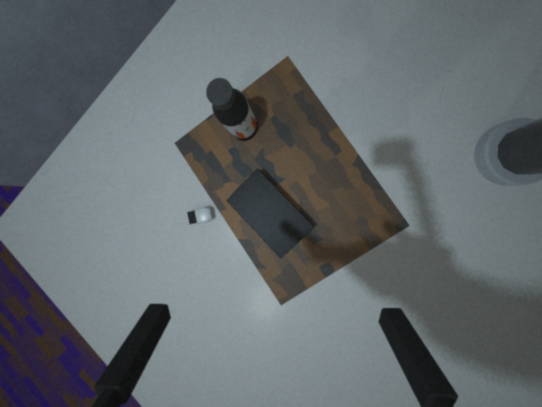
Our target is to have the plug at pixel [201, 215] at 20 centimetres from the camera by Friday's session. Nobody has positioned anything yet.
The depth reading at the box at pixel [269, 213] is 32 centimetres.
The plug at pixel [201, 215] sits 34.1 centimetres from the camera.
